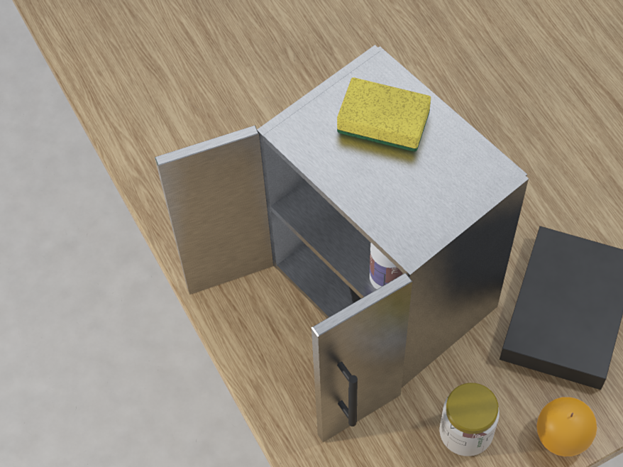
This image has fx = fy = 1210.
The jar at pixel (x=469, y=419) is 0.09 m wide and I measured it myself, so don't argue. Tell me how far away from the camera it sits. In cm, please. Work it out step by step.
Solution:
Real size = 9.0 cm, as given
Opposite edges: (442, 413), (496, 424)
Size in pixels = sqrt((496 - 442)^2 + (424 - 413)^2) = 55 px
Depth = focal length * real size / size in pixels = 1210 * 9.0 / 55 = 198.0 cm
